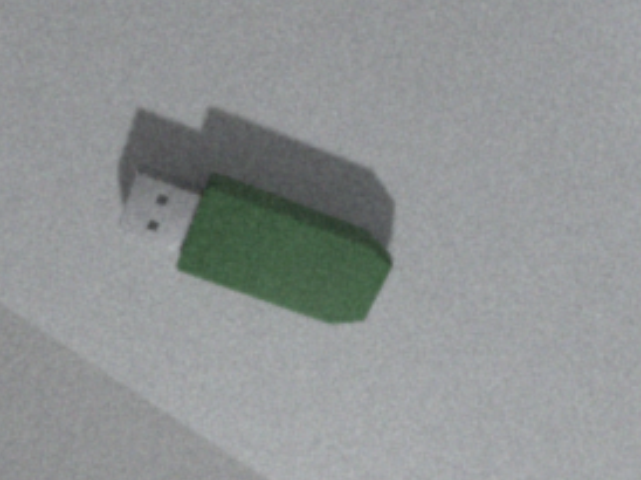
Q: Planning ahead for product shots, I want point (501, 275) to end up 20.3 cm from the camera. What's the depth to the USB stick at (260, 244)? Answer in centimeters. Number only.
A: 15.8
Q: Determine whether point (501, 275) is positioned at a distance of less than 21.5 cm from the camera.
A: yep
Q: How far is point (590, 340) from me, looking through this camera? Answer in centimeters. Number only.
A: 17.6
